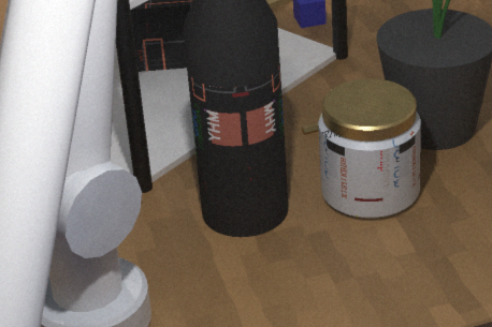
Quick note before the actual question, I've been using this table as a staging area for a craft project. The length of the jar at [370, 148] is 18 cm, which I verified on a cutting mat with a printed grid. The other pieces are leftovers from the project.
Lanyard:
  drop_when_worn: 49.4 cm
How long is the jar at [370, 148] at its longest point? 18 cm
